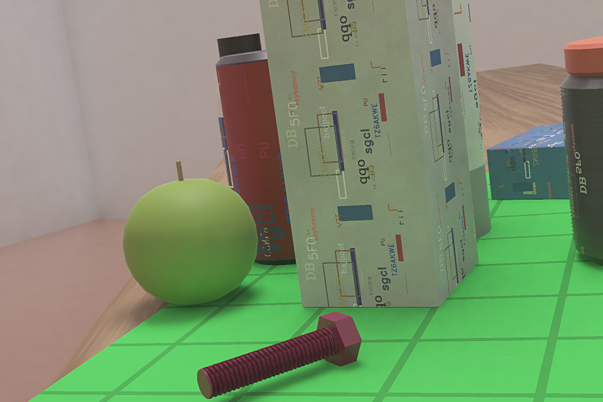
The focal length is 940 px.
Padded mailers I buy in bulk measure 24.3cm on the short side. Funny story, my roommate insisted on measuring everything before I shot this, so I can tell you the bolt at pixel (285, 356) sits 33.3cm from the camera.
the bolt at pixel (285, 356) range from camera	33.3cm.
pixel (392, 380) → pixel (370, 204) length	9.5cm.
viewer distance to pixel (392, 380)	32.6cm.
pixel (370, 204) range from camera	39.9cm.
